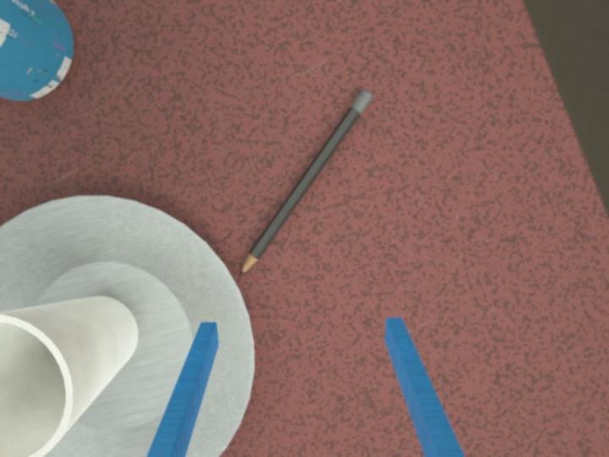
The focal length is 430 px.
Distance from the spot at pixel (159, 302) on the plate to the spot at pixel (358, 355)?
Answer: 12.6 cm
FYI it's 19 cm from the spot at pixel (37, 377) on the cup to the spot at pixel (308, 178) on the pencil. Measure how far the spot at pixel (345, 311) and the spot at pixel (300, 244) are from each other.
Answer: 5.1 cm
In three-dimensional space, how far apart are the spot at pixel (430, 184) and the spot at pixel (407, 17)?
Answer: 10.1 cm
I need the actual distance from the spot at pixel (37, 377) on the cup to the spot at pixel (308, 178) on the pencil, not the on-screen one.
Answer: 19 cm
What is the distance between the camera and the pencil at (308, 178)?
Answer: 26 cm
